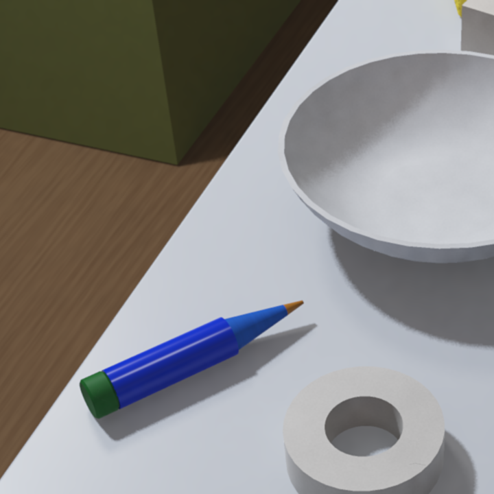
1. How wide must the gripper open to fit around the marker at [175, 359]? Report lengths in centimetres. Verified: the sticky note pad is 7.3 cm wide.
1.8 cm
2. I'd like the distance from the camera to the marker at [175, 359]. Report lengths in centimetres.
54.5 cm
